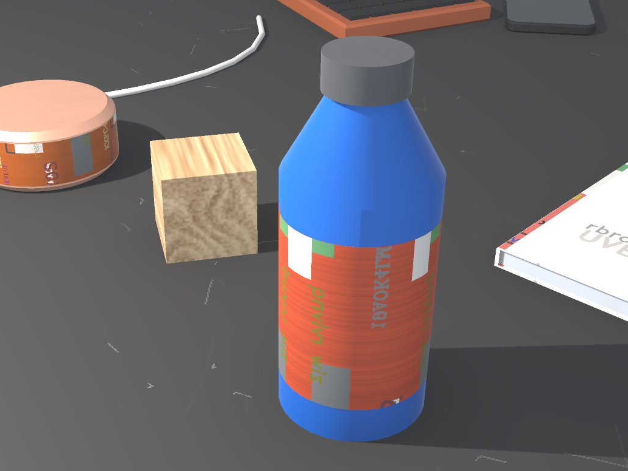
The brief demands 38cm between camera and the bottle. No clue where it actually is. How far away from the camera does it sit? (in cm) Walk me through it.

Physical size ≈ 14.6 cm
Edges: (358, 441), (364, 36)
Size in pixels = √((364 − 358)² + (441 − 36)²) = 405 px
Focal length ≈ 1000 px
Depth = focal length × physical size ÷ size in pixels = 1000 × 14.6 ÷ 405 = 36.0 cm
